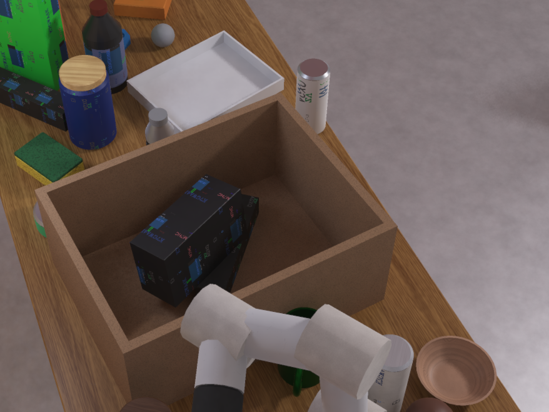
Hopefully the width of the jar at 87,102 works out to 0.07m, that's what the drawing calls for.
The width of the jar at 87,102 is 0.08m.
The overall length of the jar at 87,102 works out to 0.16m.
